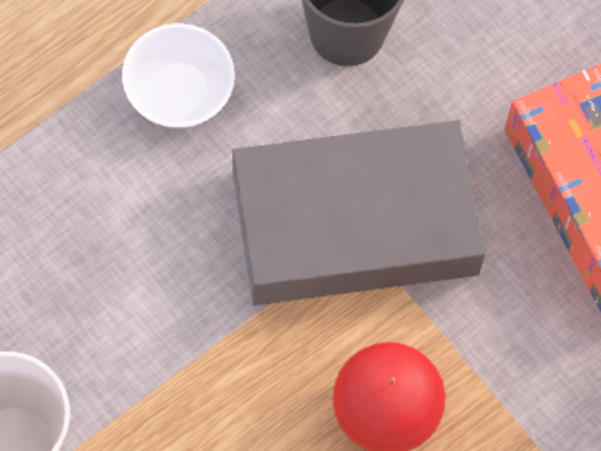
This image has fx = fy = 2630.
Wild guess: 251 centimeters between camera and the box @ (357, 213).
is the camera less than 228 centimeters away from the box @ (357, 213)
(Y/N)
Y
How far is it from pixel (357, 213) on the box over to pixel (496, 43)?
about 20 centimeters
